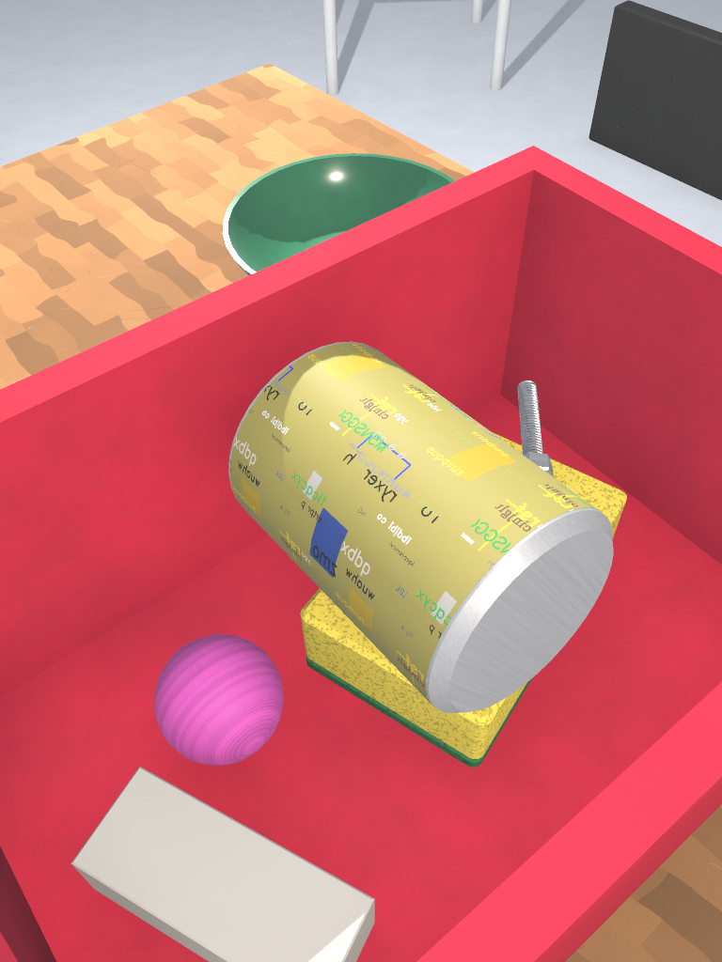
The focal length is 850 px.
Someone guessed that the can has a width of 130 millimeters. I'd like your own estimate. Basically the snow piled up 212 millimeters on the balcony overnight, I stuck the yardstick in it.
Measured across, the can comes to 71 millimeters.
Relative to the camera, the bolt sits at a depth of 331 millimeters.
